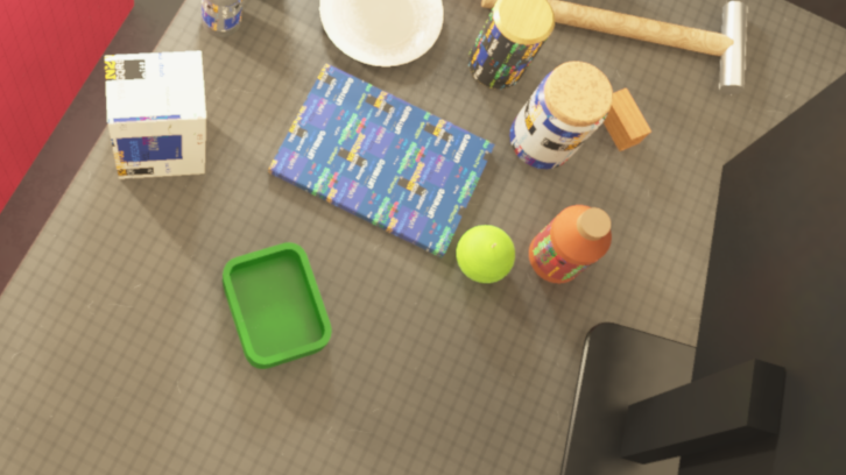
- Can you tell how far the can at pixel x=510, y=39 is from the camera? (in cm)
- 113.3 cm
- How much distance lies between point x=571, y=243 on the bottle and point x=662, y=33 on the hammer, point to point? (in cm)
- 33.1 cm
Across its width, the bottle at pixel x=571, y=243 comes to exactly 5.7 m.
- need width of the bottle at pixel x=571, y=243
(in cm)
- 5.7 m can't be right. It looks like about 5.7 cm.
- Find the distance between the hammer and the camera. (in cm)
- 126 cm
